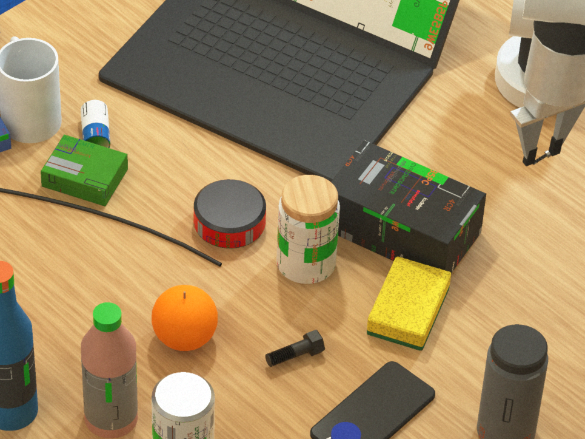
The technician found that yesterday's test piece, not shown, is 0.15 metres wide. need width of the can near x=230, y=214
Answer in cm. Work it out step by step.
Distance ≈ 280.5 cm
Endpoints: (193, 213), (265, 213)
Apparent size = 265 − 193 = 72 px
Focal length ≈ 2410 px
Real size = distance × apparent size ÷ focal length = 280.5 × 72 ÷ 2410 = 8.4 cm
